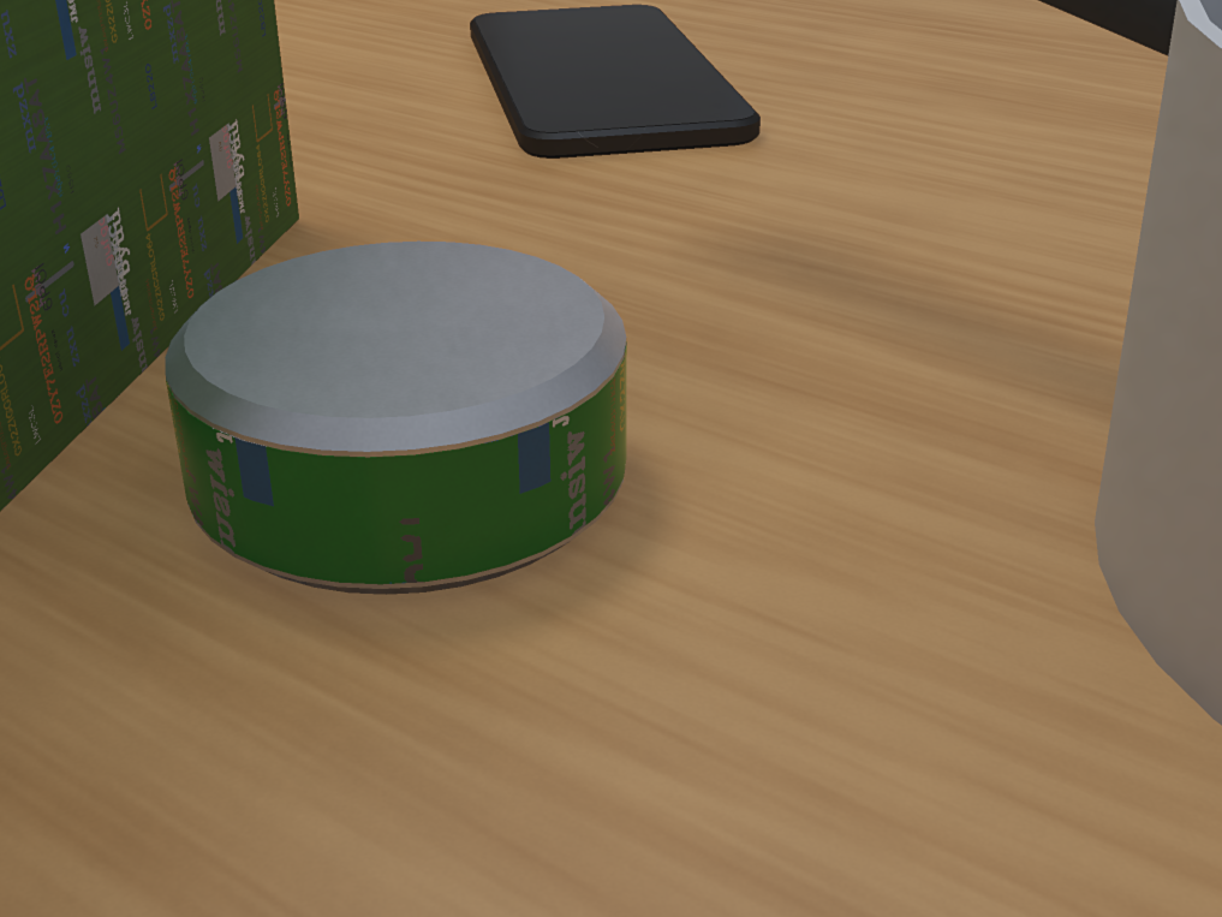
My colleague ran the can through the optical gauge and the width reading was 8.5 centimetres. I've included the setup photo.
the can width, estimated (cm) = 8.5
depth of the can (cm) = 25.8
